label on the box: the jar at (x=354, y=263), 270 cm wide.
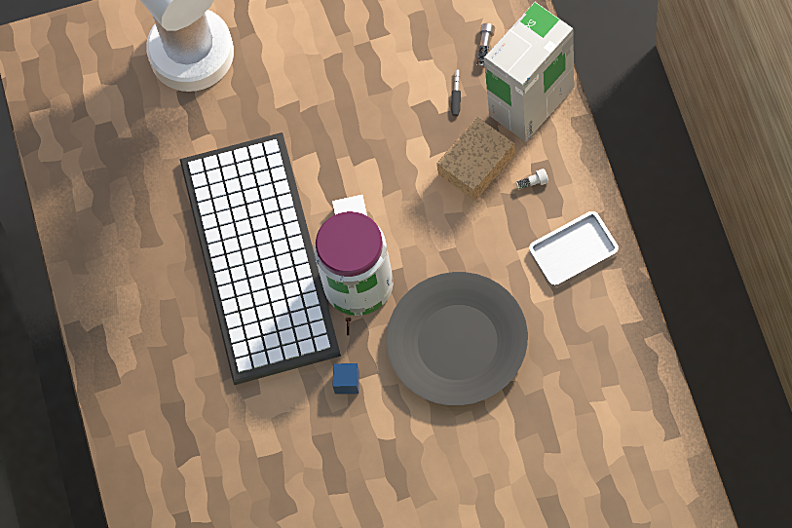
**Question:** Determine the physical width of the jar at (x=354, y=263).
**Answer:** About 8 cm, going by the photo. Is 270 cm a typo?

